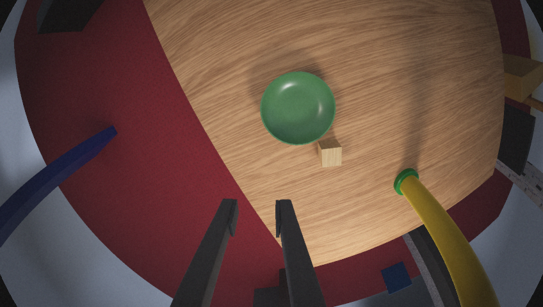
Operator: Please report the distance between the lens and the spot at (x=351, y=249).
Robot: 61.4 centimetres
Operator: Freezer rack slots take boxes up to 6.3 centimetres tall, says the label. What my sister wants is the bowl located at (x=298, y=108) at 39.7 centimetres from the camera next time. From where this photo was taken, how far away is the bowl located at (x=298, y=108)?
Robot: 38.5 centimetres
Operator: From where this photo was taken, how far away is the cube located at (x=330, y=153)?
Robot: 38.4 centimetres
